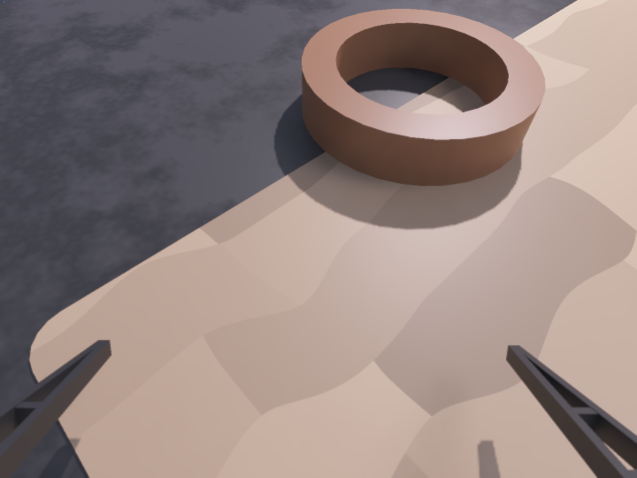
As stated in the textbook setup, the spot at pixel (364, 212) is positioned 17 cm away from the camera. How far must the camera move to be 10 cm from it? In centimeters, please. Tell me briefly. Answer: It works out to 7 cm.
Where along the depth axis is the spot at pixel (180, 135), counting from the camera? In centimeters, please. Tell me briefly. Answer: That's 20 cm.
